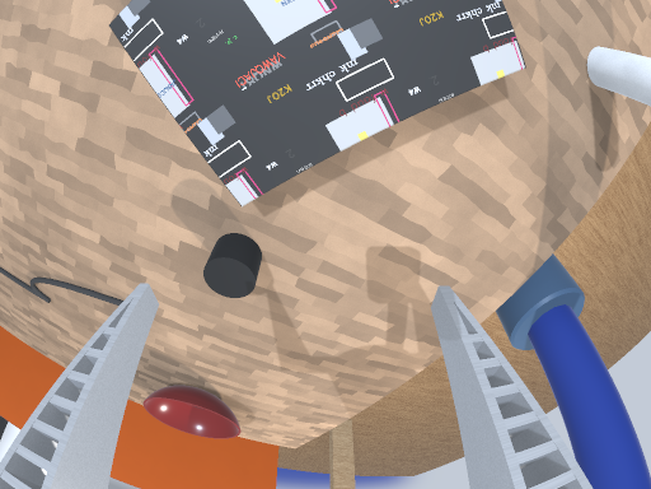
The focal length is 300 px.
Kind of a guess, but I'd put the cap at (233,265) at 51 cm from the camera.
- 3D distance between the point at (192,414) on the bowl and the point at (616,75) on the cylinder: 56 cm
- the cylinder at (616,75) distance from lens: 10 cm
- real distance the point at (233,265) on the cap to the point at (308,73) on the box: 12 cm
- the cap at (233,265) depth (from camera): 18 cm
